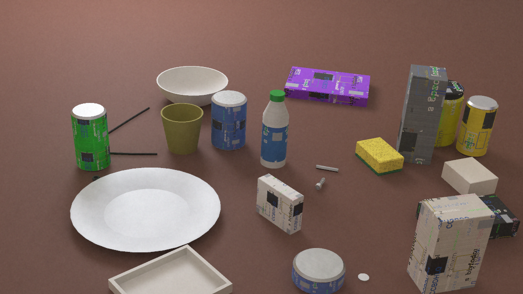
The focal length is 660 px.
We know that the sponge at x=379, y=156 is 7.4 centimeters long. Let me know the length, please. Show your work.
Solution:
True size ≈ 7.4 cm (from the question)
No estimate is needed, so the answer is 7.4 cm.
